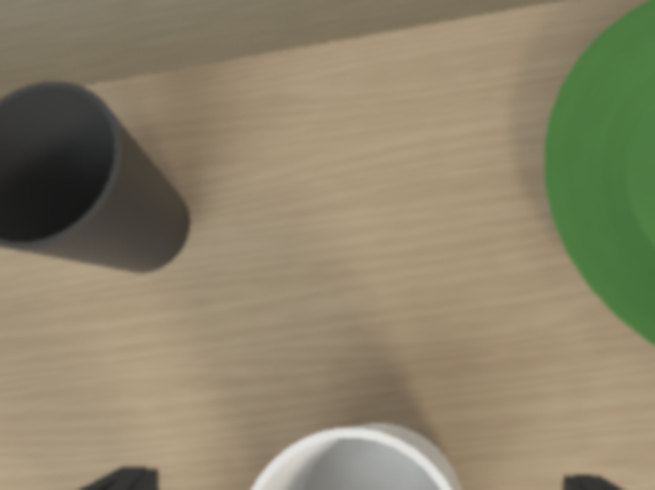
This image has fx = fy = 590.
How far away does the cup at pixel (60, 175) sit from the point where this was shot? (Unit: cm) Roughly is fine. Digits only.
33
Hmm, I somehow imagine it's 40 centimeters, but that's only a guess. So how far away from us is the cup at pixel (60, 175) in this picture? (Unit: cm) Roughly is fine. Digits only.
33
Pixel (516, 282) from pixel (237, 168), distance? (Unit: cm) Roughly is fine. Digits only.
18
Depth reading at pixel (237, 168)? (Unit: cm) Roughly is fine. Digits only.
36
